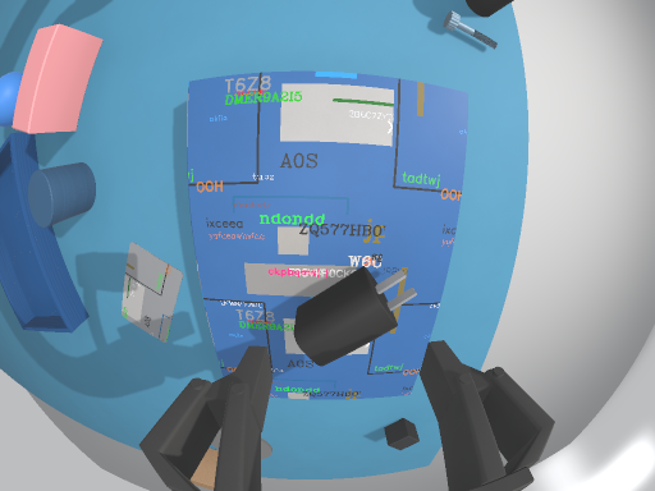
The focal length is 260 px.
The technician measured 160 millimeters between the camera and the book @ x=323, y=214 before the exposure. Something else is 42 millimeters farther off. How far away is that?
202 millimeters
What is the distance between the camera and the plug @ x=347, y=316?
approx. 136 millimeters
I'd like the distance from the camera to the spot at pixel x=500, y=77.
approx. 151 millimeters
